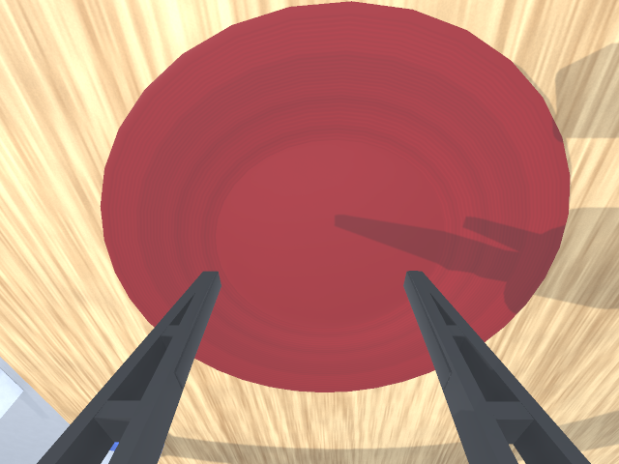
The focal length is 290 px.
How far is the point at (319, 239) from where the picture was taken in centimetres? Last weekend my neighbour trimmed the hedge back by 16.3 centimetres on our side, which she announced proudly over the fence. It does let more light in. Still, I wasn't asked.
about 16.6 centimetres

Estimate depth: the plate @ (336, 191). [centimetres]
about 15 centimetres

